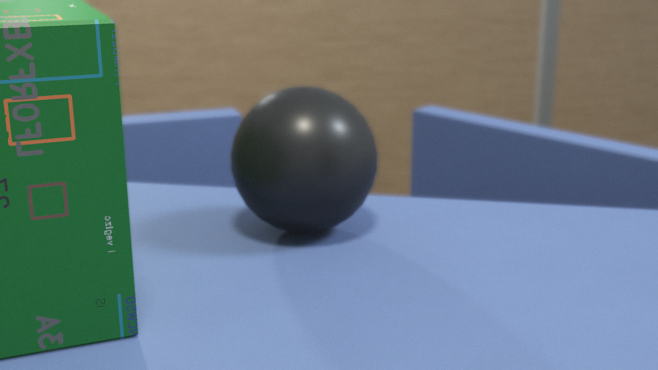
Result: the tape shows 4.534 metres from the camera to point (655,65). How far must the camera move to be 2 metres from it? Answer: 2.534 metres
